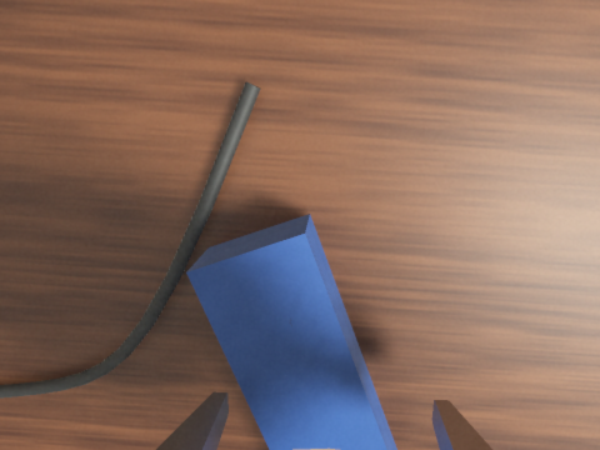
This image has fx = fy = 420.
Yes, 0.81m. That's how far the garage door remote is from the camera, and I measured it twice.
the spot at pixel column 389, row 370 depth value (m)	0.148
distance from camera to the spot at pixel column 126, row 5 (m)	0.123
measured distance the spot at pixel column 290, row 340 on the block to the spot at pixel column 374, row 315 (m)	0.034
